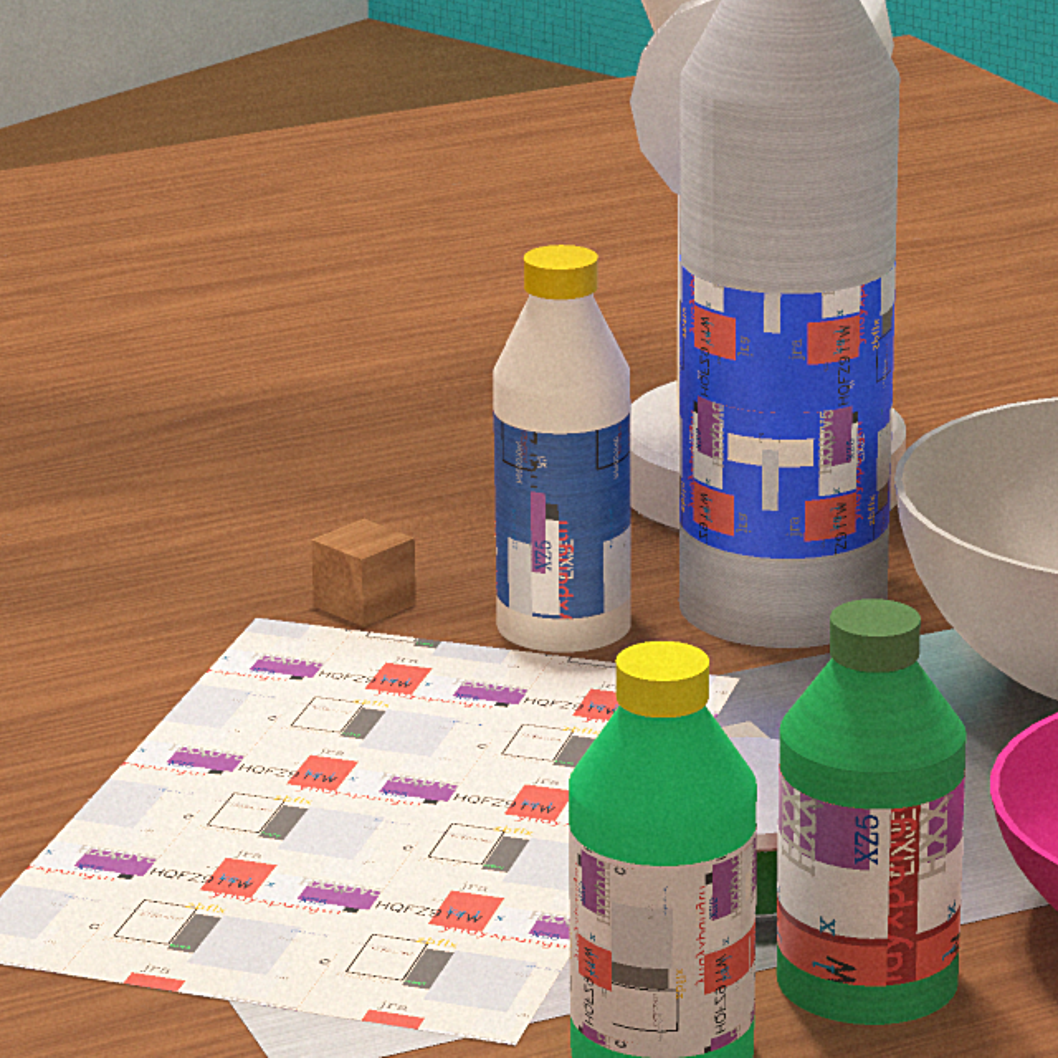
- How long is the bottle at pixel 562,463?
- 0.17 m
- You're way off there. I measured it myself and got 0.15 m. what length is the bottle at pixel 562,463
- 0.15 m
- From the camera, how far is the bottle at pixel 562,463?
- 1.36 m
